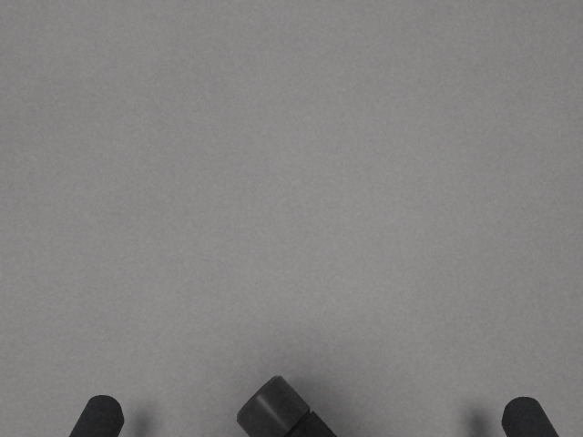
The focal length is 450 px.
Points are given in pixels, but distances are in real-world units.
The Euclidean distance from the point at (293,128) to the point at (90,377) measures 92mm.
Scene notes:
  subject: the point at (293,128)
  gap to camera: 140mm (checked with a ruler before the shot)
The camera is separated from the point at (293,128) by 140mm.
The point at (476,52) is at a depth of 145mm.
